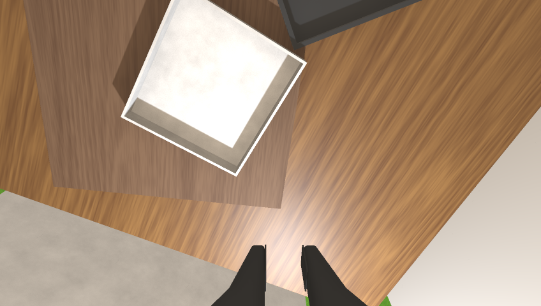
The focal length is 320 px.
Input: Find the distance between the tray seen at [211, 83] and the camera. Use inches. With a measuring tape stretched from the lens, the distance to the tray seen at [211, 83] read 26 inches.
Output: 26 inches
